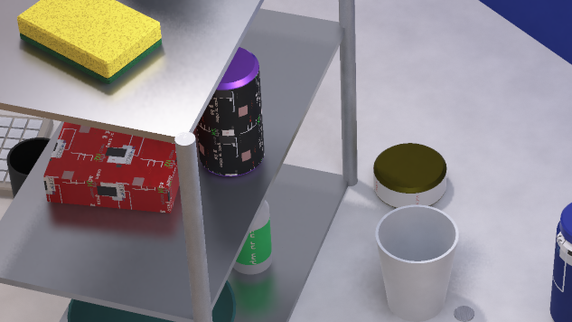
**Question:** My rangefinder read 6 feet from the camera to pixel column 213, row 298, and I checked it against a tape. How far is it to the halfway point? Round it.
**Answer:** 3 feet

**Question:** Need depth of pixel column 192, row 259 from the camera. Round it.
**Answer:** approx. 6 feet

